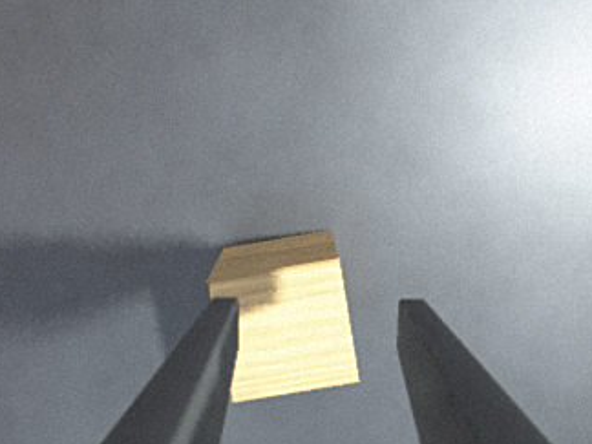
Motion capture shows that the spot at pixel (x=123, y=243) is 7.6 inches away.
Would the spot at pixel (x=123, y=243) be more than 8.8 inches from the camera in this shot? nope
